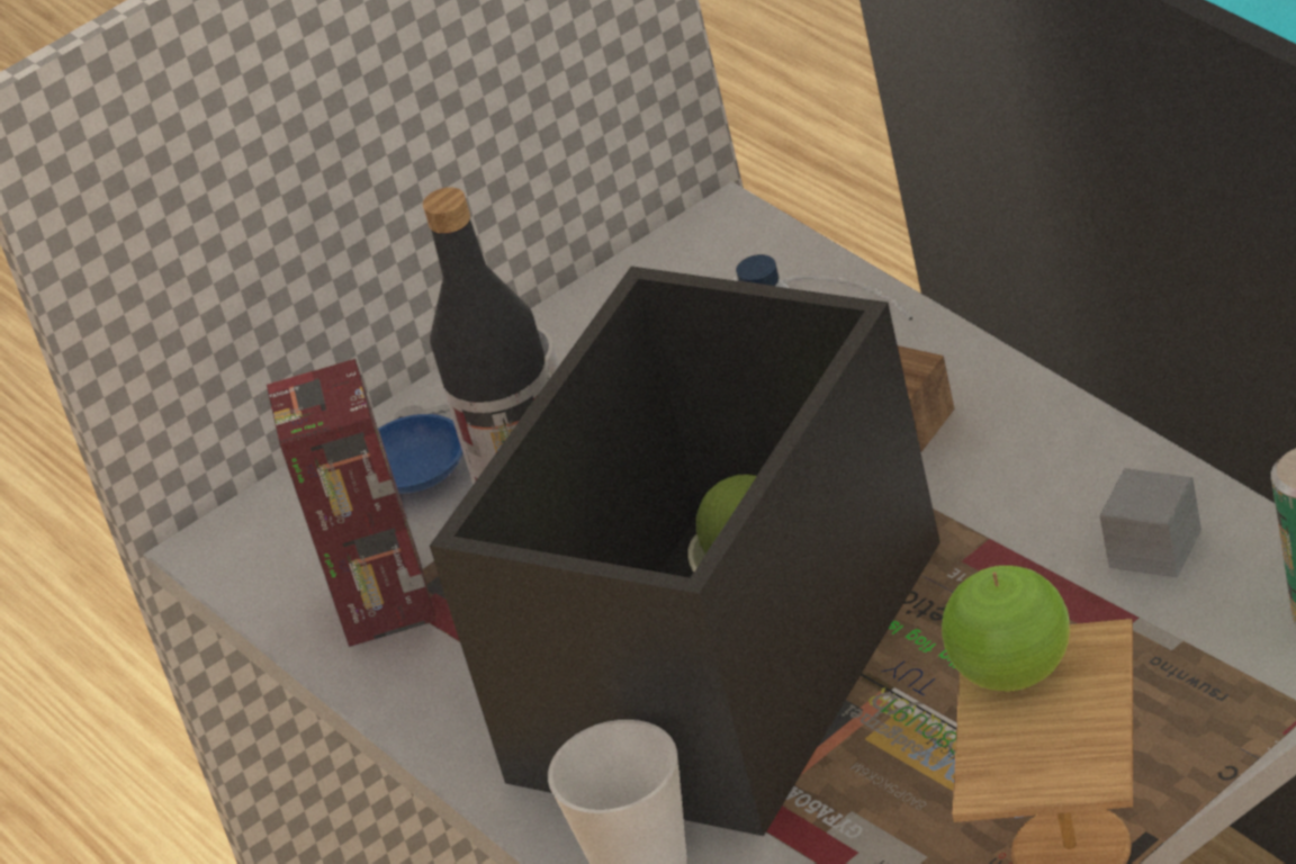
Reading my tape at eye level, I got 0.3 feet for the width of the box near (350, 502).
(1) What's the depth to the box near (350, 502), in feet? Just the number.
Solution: 13.2
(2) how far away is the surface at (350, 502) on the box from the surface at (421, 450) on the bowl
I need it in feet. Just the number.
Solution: 1.1
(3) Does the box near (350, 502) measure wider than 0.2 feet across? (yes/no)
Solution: yes
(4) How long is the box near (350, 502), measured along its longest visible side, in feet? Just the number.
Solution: 0.9
